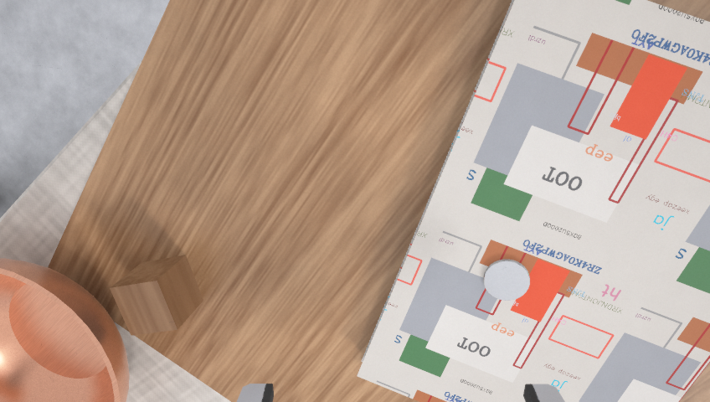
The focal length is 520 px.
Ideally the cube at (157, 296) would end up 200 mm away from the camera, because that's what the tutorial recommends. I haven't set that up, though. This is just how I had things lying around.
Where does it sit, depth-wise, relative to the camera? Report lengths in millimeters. 231 mm
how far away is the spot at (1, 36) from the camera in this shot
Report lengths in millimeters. 1202 mm
